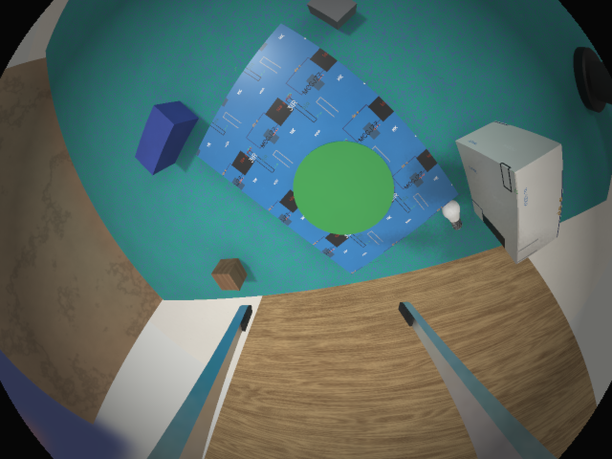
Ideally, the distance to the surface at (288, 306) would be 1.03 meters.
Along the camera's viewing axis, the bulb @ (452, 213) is 0.17 meters out.
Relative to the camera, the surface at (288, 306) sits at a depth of 0.75 meters.
